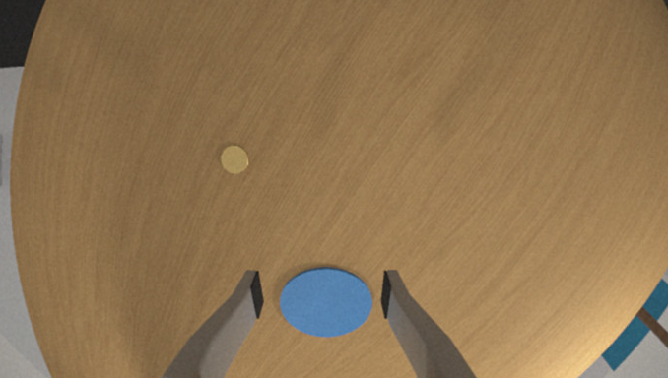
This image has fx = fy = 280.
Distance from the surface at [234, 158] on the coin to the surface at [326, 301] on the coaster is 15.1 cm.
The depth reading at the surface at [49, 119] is 18.6 cm.
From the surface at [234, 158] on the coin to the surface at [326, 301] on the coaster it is 15.1 cm.
